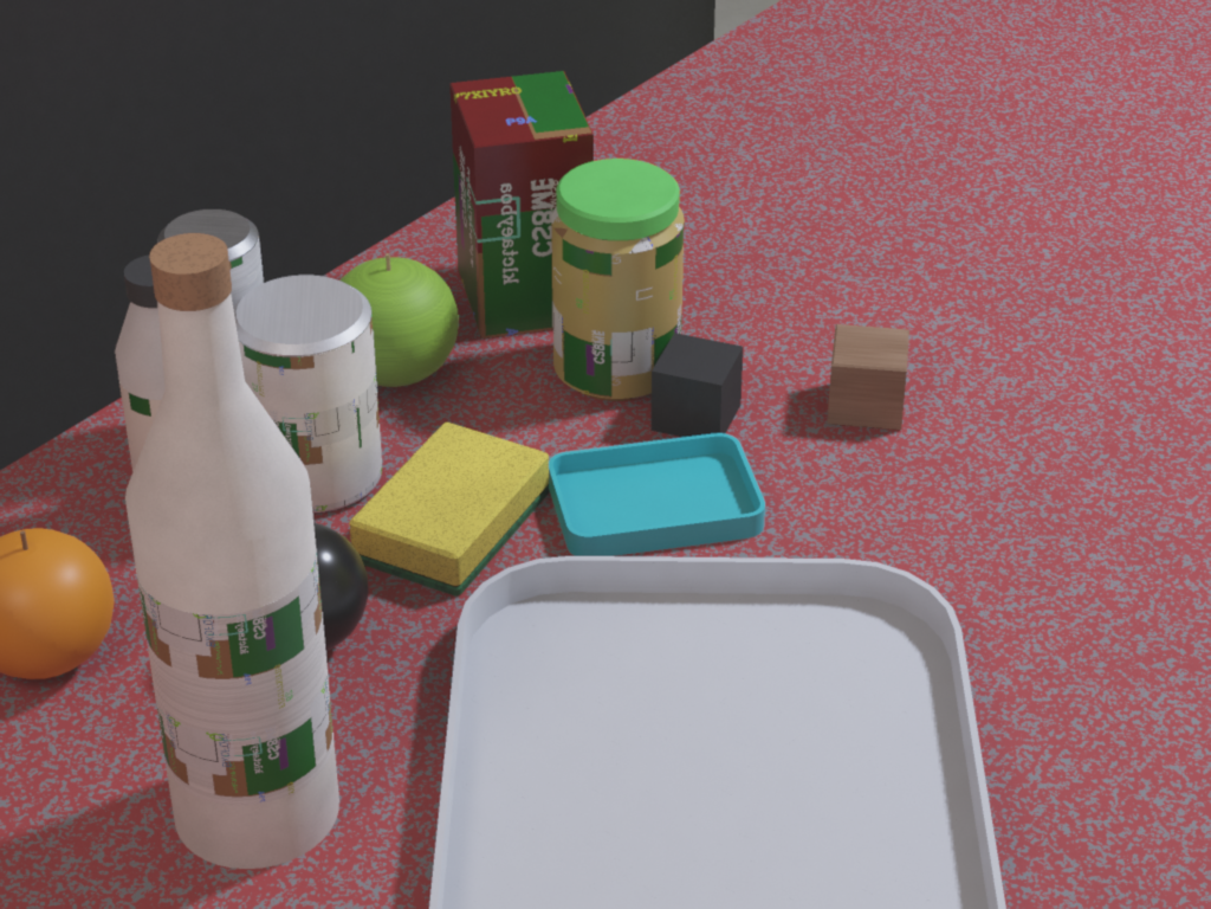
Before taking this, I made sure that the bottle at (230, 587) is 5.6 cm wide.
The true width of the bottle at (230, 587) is 5.6 cm.
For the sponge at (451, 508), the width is 5.3 cm.
